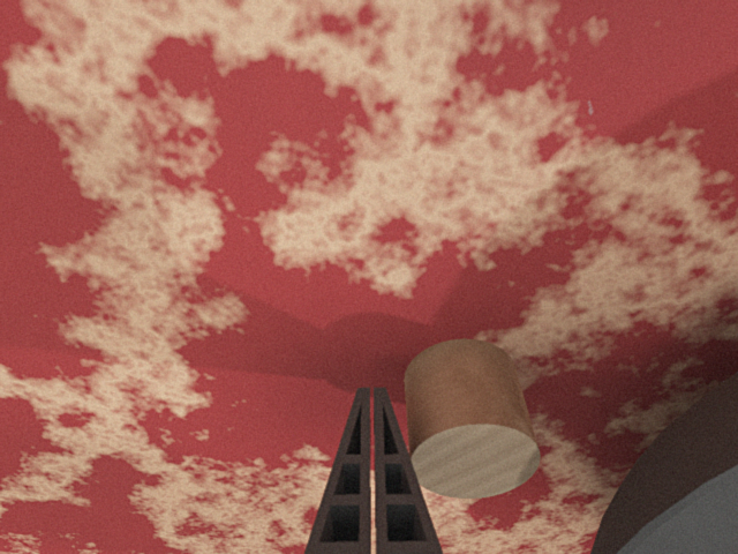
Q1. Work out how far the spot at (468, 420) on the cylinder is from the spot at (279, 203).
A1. 64 mm

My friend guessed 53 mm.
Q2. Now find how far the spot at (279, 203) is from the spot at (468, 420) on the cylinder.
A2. 64 mm

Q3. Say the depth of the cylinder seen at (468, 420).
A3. 117 mm

